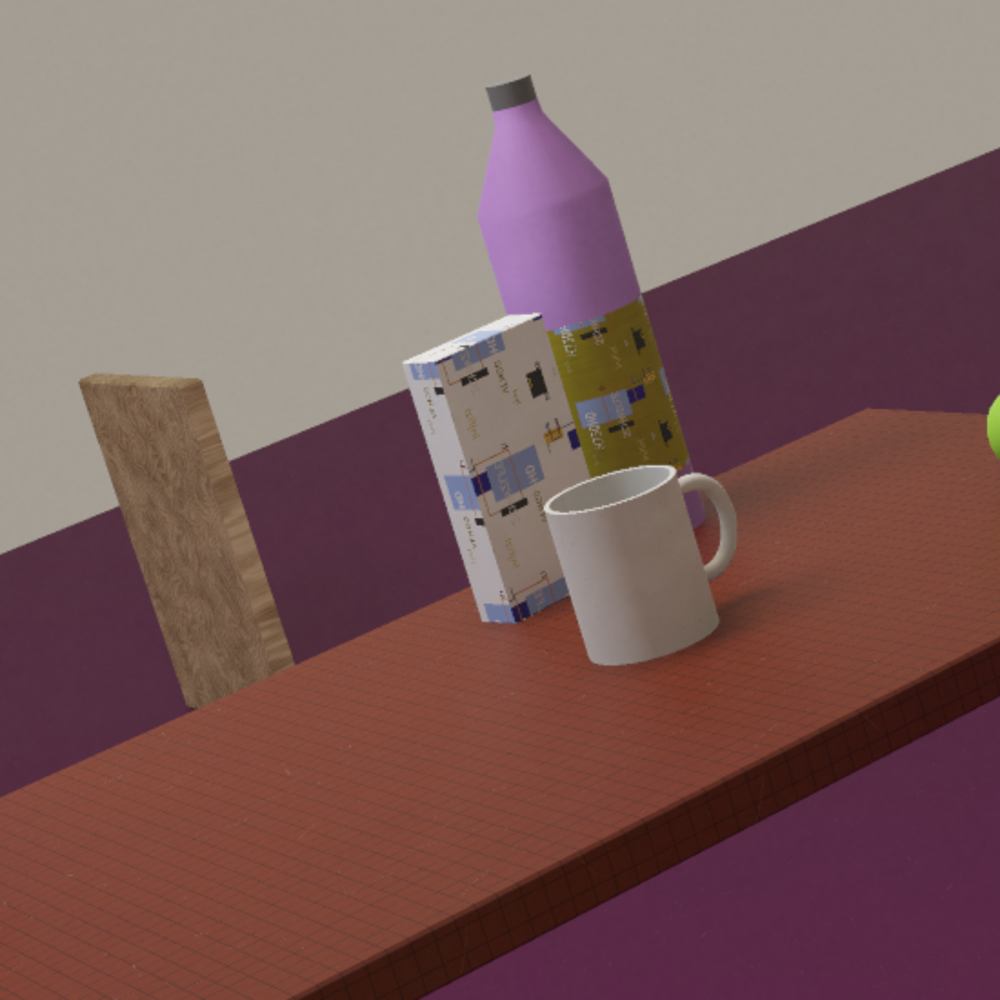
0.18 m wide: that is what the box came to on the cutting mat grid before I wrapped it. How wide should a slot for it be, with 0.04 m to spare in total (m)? That comes to 0.22 m.
